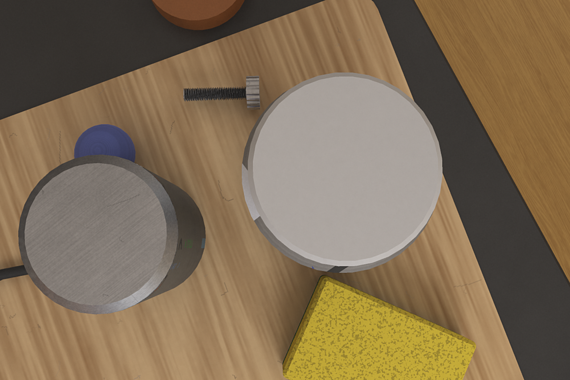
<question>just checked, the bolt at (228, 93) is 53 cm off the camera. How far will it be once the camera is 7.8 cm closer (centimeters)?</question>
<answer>45.2 cm</answer>
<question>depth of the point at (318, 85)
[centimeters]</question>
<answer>35 cm</answer>
